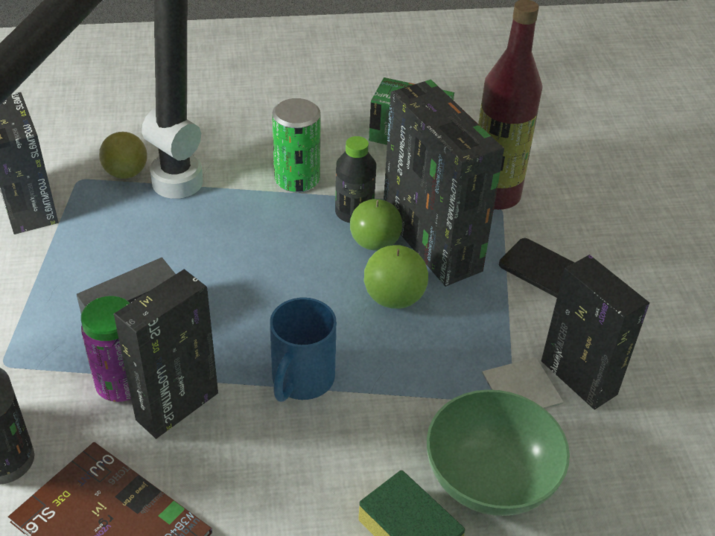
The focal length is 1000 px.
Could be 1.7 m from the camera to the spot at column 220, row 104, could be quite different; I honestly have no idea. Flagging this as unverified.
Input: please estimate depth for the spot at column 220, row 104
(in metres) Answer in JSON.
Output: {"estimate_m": 1.573}
